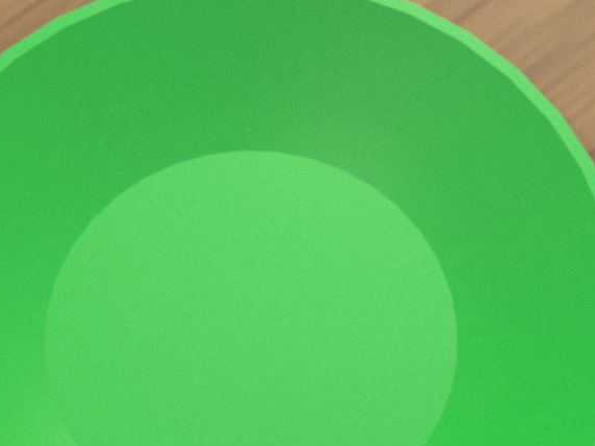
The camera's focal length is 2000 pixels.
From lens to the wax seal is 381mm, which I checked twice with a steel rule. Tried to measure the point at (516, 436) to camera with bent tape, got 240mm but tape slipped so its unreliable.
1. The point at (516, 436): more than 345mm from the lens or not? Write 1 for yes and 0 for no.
1
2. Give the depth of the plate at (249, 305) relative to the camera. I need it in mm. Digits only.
431
